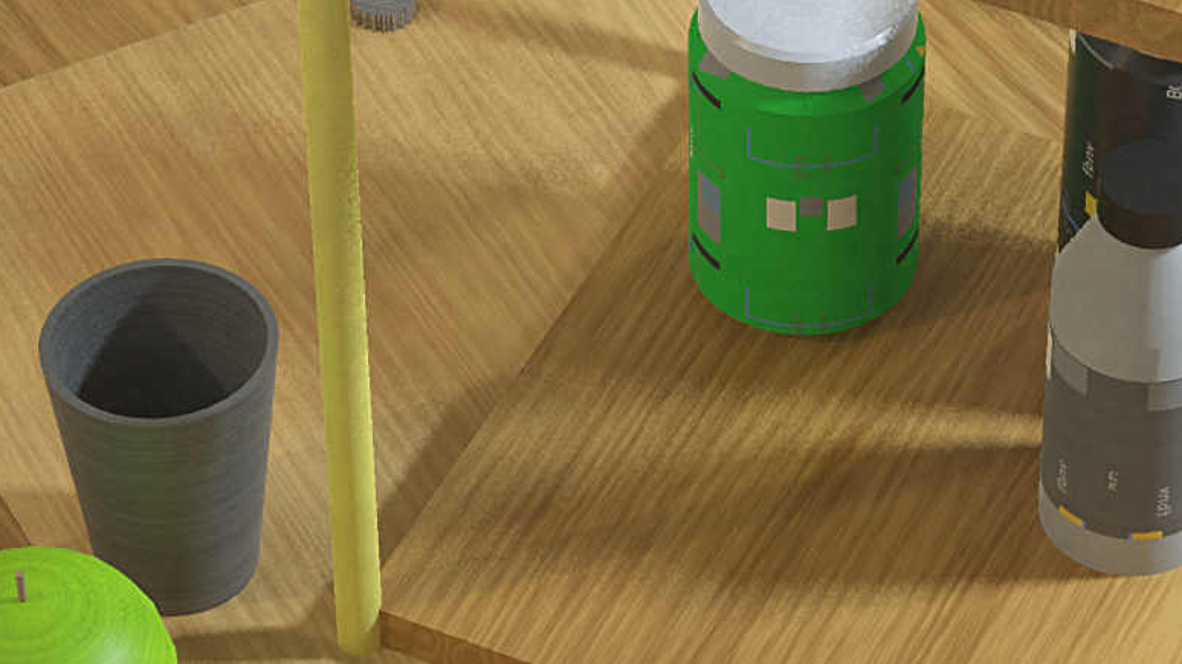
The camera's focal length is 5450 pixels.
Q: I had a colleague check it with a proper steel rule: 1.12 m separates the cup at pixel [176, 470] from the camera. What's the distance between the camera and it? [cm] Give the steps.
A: Distance from the camera = 112.0 cm (as stated)
Answer: 112.0 cm
